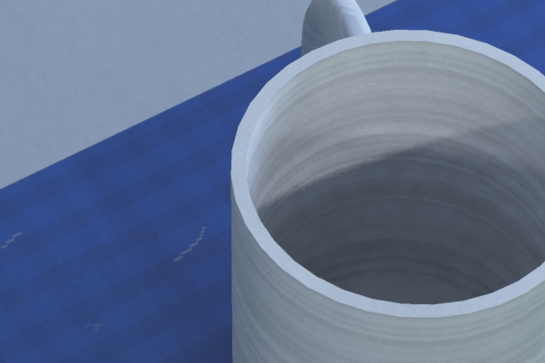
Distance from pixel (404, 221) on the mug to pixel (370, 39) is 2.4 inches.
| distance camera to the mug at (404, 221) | 20.3 inches |
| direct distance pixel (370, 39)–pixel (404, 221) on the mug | 2.4 inches |
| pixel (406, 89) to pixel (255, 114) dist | 1.6 inches |
